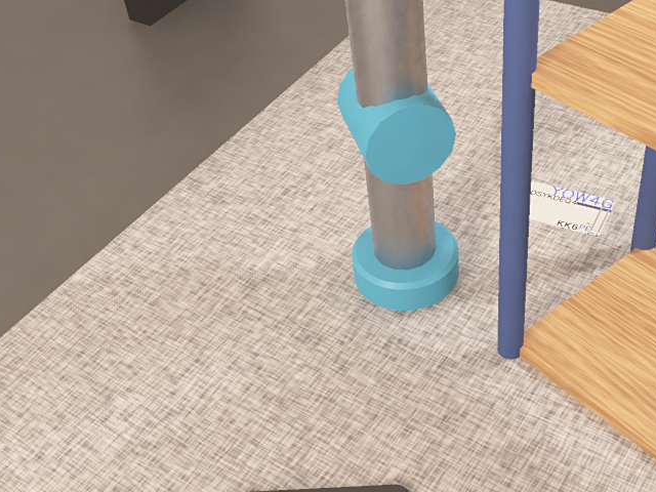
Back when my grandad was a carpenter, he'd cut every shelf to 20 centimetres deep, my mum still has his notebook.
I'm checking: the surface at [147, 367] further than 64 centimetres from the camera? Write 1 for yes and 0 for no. 1
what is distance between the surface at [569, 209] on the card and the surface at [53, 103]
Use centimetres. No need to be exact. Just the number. 172
